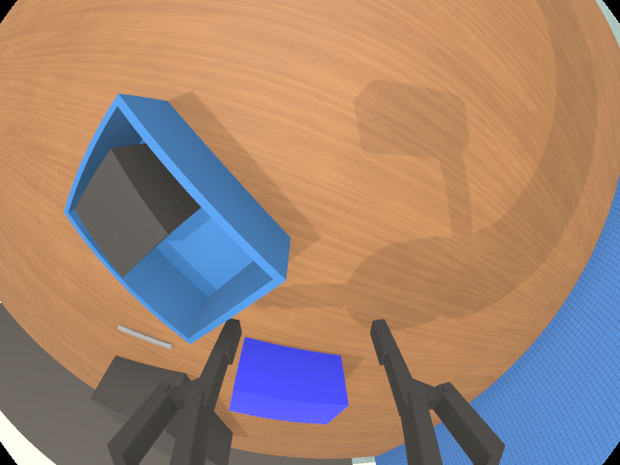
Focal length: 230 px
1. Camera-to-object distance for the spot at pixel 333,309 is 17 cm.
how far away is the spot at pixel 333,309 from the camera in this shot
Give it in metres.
0.17 m from the camera.
